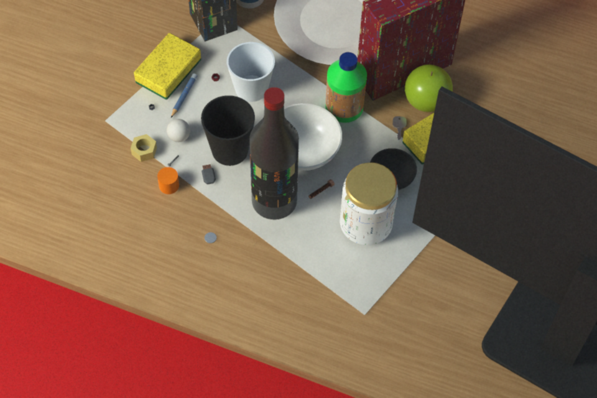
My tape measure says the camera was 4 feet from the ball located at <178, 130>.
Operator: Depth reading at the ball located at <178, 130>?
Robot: That's 4 feet.
